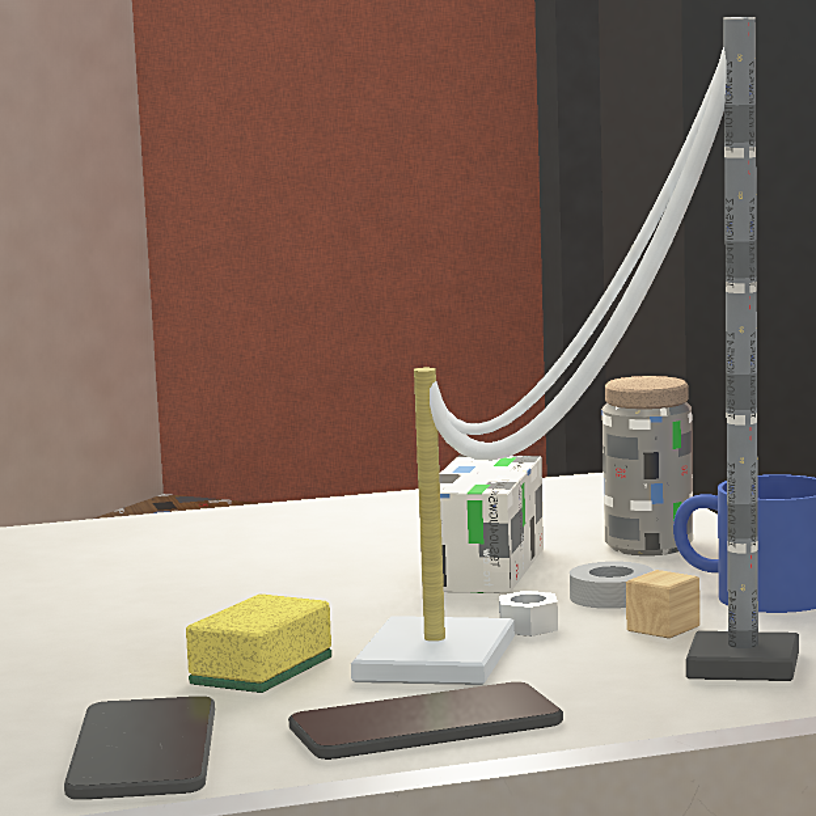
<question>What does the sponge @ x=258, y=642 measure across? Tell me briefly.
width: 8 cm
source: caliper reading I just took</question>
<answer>8 cm wide.</answer>
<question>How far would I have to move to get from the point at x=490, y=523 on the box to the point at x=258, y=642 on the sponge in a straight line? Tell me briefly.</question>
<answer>It comes to 22 cm.</answer>
